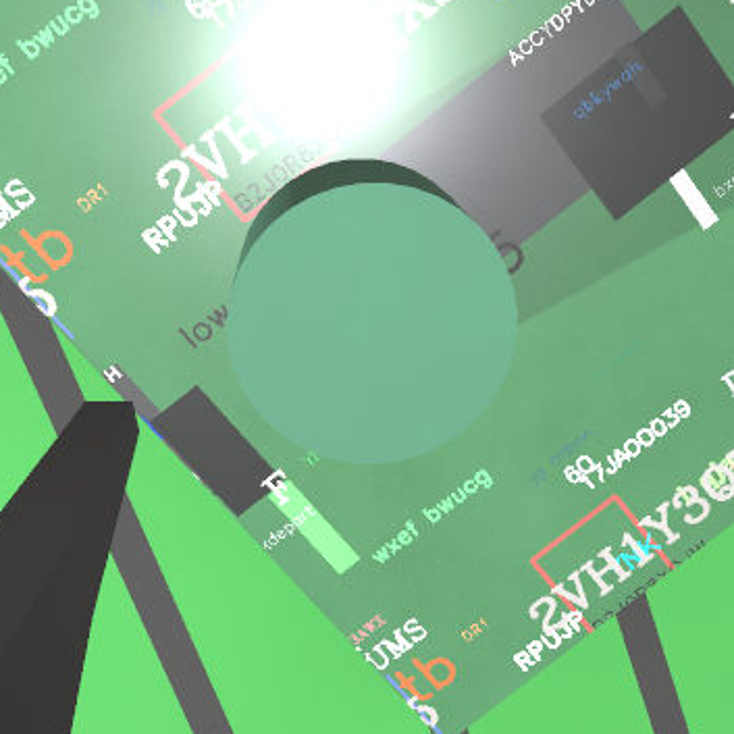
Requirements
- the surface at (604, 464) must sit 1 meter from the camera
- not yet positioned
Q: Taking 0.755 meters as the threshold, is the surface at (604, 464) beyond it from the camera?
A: No
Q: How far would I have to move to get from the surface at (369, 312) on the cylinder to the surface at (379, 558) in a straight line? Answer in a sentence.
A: From the surface at (369, 312) on the cylinder to the surface at (379, 558) it is 0.08 meters.
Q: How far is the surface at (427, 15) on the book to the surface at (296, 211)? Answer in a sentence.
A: As the crow flies, the surface at (427, 15) on the book to the surface at (296, 211) is 0.06 meters.
